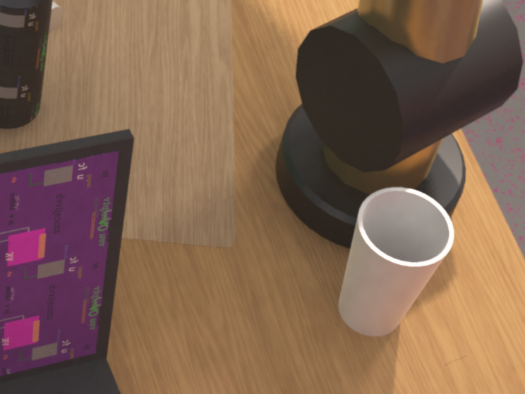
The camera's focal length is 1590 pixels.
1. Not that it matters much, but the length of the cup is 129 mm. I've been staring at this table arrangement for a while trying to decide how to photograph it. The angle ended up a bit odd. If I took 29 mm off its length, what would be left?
100 mm
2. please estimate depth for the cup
roughly 1256 mm
